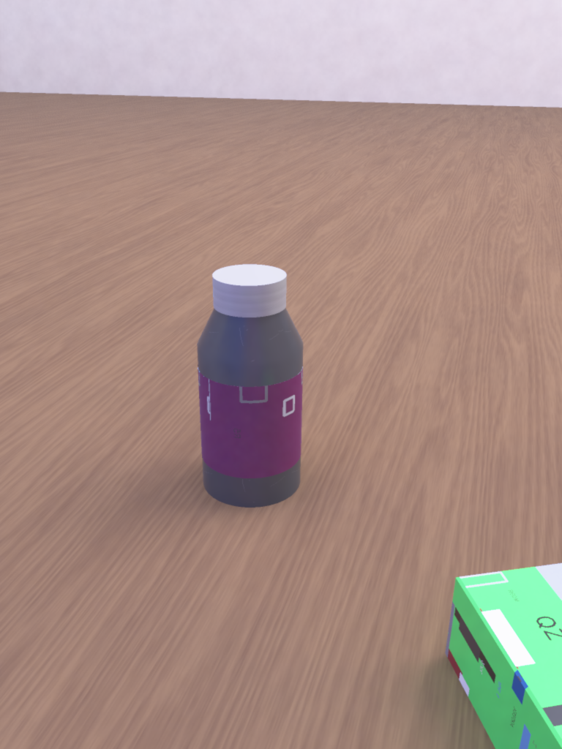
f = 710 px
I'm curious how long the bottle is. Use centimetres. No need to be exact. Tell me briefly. Probably 10 cm.
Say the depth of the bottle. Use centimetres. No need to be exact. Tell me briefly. About 28 cm from the camera.
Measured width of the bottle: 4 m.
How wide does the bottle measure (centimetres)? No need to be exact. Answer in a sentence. It looks closer to 4 cm, so I'd double-check that 4 m.
